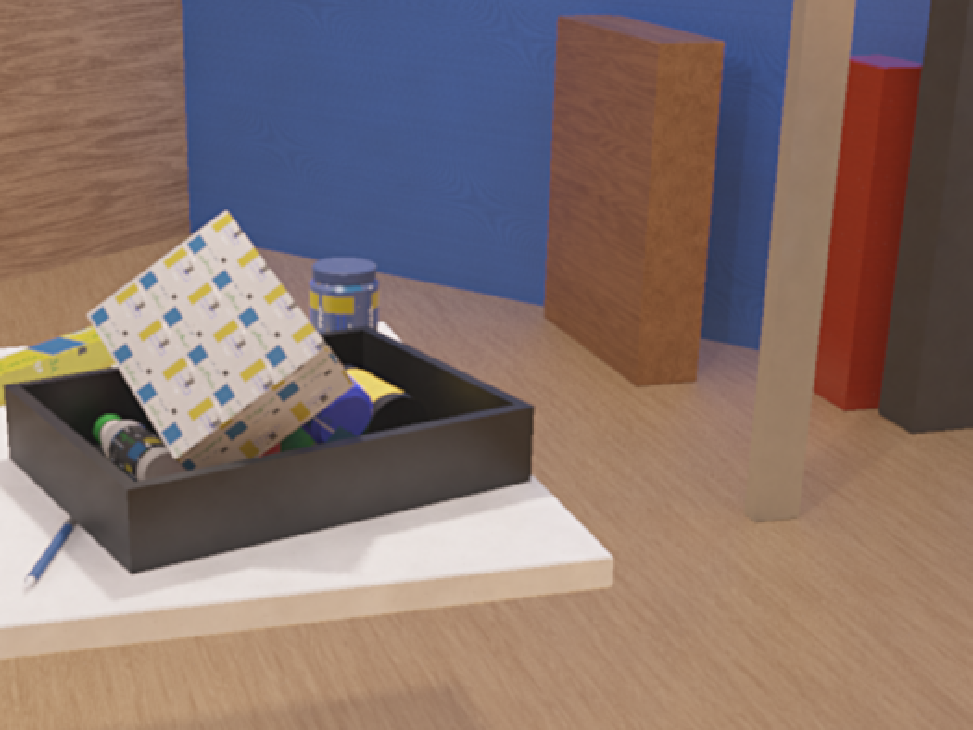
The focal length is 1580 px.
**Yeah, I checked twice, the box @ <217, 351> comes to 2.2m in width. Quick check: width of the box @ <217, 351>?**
That 2.2m doesn't fit this picture. I'd estimate 0.16m.

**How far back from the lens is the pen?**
About 1.29m.

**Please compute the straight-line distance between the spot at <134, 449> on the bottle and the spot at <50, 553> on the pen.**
About 0.17m.

